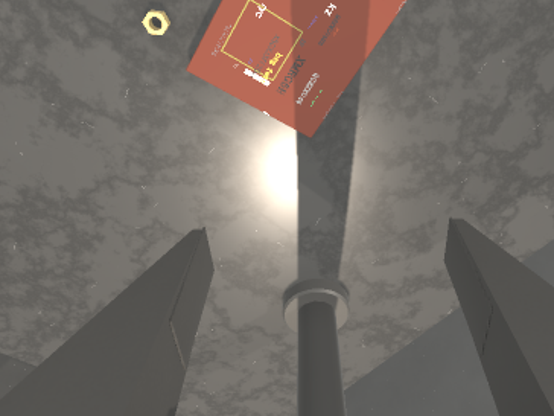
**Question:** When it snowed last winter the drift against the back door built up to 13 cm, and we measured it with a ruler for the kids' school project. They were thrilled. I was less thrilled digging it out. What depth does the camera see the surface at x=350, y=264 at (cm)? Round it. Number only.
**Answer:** 55

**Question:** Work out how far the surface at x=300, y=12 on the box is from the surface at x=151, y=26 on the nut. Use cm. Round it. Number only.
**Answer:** 14

